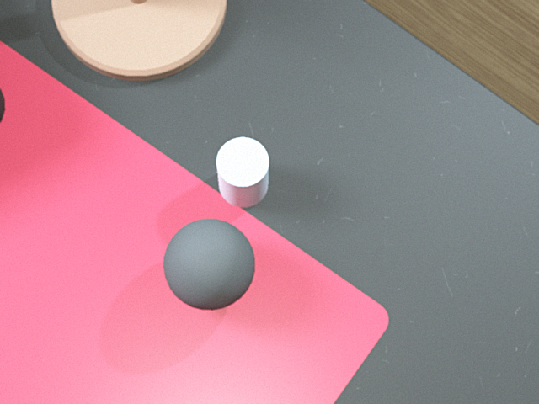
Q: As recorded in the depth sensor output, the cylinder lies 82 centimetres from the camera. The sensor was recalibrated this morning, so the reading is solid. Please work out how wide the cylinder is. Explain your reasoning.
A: Depth ~ 82.0 cm (given)
Edges: (218, 172), (268, 172)
Apparent span = 268 - 218 = 50 px
Focal length ~ 1160 px
Real span = depth * apparent span / focal length = 82.0 * 50 / 1160 = 3.5 cm
